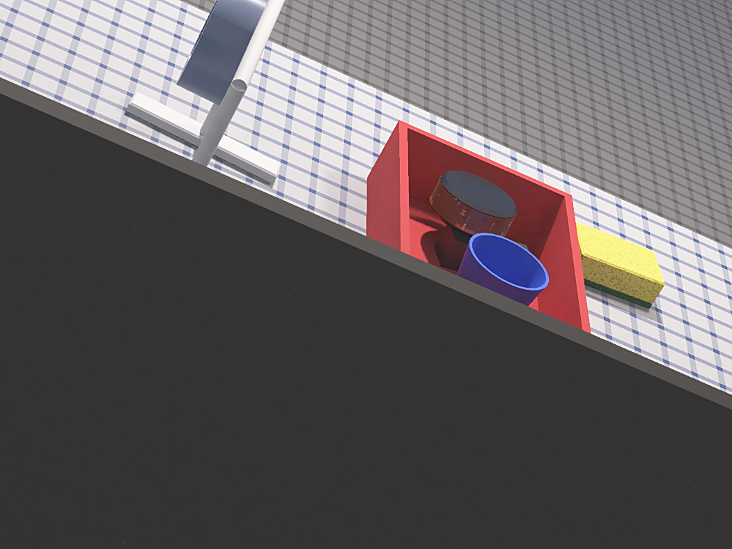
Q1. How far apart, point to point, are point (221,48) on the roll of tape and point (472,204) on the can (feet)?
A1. about 1.1 ft

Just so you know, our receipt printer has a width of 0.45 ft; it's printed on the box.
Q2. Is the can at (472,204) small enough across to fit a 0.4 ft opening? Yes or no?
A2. yes

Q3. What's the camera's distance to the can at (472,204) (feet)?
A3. about 7.8 ft

